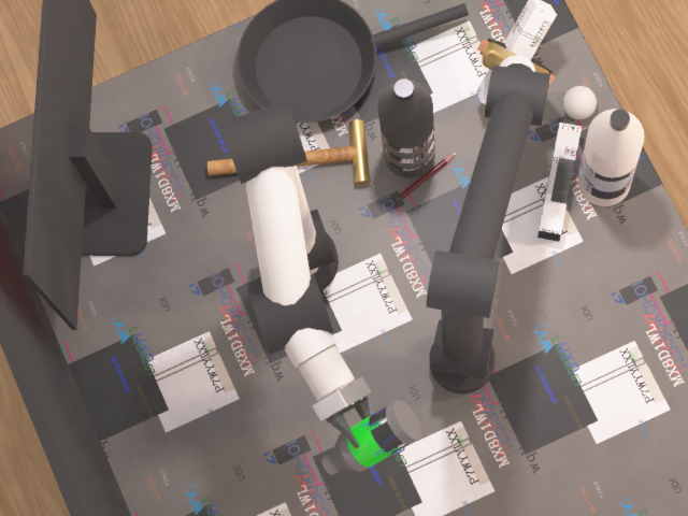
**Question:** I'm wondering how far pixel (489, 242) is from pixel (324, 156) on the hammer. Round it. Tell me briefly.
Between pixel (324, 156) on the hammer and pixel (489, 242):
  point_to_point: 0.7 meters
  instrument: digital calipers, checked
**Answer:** According to the information above, 0.7 meters.

